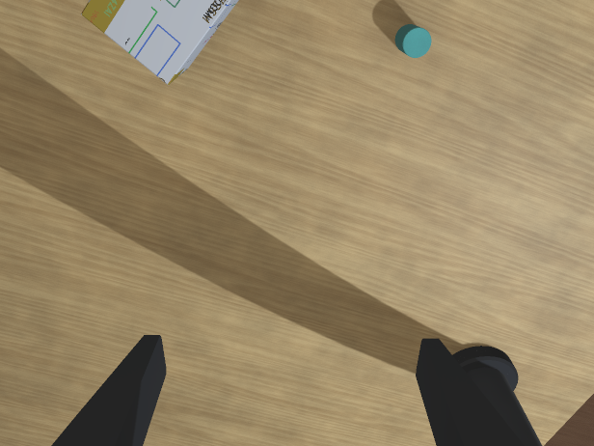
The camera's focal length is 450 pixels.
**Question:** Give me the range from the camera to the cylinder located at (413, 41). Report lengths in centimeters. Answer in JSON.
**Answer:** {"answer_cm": 35}

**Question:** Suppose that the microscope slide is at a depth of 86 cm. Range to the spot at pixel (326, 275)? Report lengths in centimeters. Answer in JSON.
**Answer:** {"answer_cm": 49}

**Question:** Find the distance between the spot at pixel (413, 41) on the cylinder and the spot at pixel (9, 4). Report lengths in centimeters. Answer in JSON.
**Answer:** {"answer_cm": 32.3}

